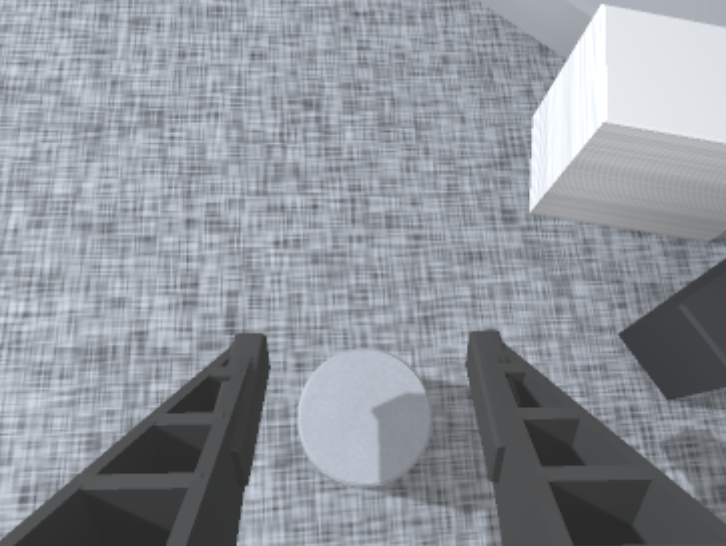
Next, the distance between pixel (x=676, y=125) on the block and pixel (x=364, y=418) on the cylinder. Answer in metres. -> 0.116
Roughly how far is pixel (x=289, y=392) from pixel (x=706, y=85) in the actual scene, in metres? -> 0.153
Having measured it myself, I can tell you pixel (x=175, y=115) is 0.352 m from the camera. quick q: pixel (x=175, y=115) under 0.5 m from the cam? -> Yes
